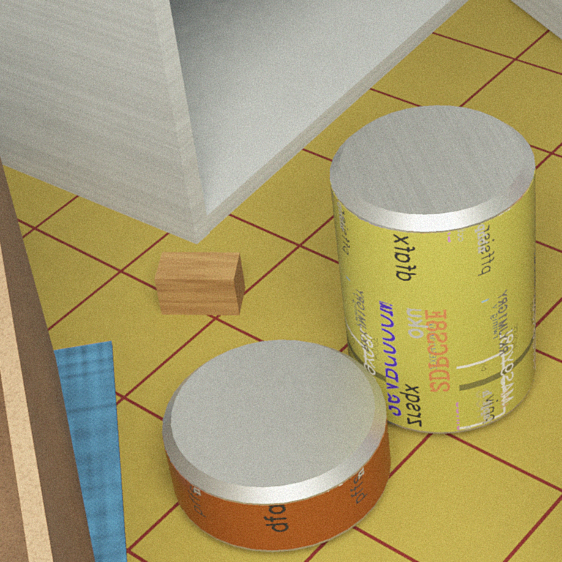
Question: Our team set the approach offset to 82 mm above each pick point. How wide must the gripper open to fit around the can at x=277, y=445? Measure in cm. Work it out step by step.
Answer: Depth ≈ 58.1 cm
Edge pixels: (166, 456), (388, 435)
Apparent size = sqrt((388 - 166)^2 + (456 - 435)^2) = 223 px
Focal length ≈ 1570 px
Physical size = depth * apparent size / focal length = 58.1 * 223 / 1570 = 8.3 cm
